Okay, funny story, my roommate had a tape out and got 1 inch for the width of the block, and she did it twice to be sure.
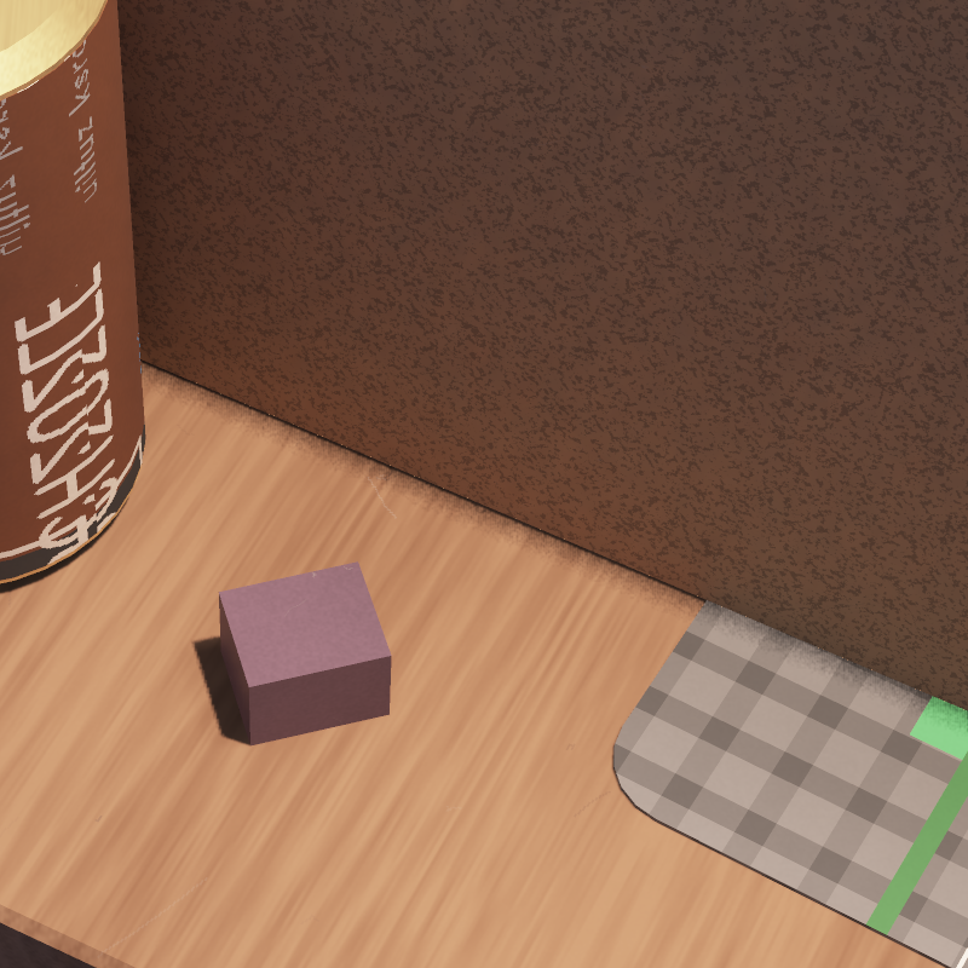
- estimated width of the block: 1 inch
